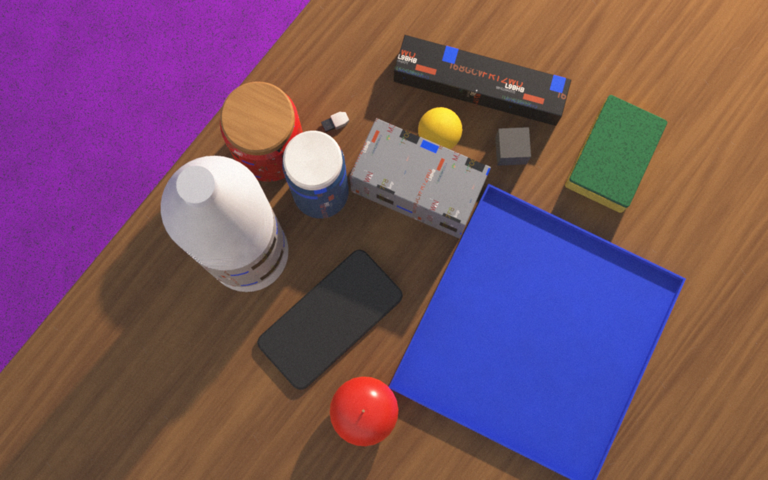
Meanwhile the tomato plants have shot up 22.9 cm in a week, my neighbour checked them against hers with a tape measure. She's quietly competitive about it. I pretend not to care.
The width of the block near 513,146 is 3.6 cm.
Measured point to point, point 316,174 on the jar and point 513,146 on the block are 23.8 cm apart.
